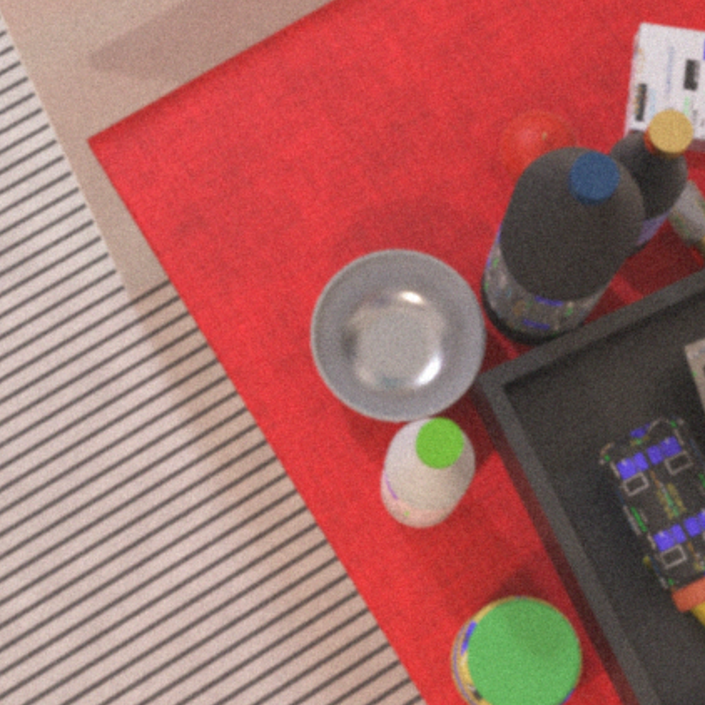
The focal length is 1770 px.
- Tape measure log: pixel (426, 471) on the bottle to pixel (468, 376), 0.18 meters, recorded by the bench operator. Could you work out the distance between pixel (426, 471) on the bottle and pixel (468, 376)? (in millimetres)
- 180 millimetres.
